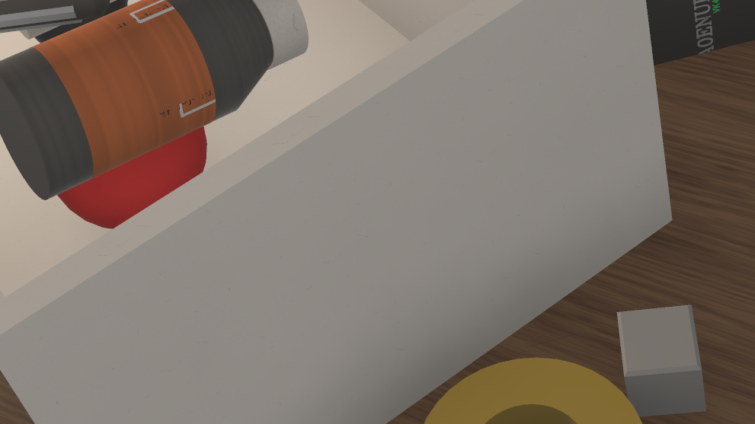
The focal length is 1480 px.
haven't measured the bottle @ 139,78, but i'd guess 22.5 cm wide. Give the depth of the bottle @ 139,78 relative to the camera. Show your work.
Physical span ≈ 4.4 cm
Endpoints: (121, 8), (181, 136)
Apparent span = sqrt((181 - 121)^2 + (136 - 8)^2) = 141 px
Depth = focal length * physical span / apparent span = 1480 * 4.4 / 141 = 46.2 cm
